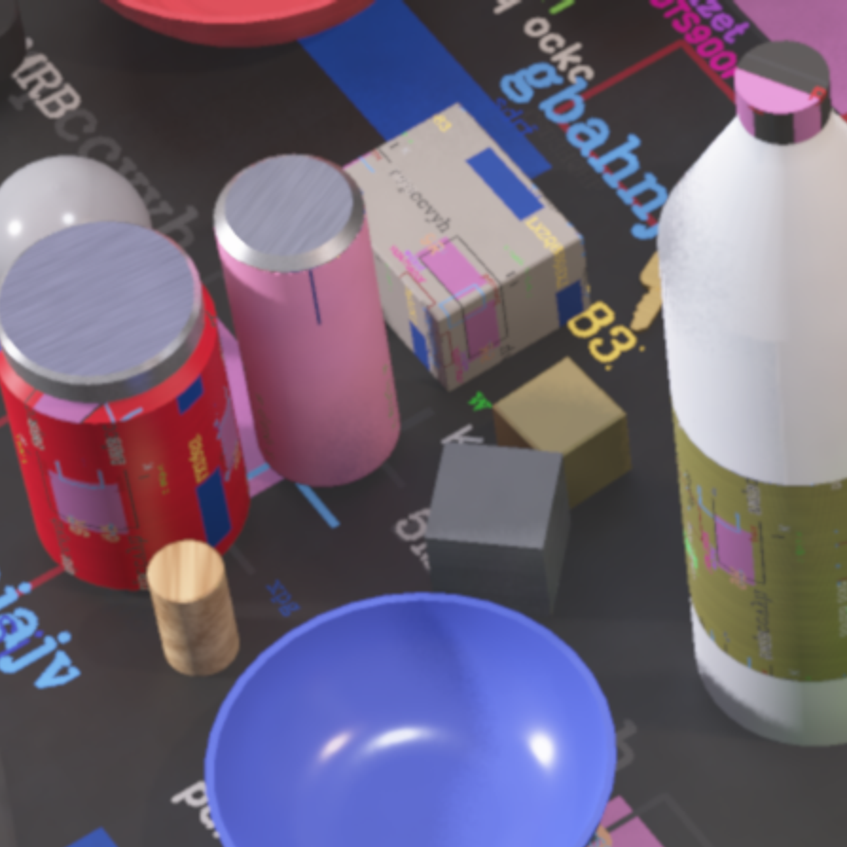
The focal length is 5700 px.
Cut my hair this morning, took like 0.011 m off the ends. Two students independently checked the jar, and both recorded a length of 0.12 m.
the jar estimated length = 0.12 m
